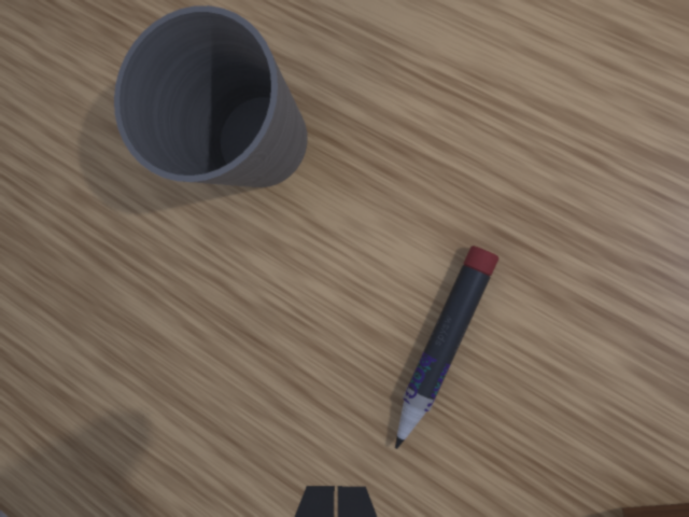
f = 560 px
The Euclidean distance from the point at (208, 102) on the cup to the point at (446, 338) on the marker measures 19.4 cm.
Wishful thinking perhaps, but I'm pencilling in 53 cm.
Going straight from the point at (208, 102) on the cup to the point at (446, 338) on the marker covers 19.4 cm.
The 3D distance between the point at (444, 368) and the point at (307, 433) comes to 9.4 cm.
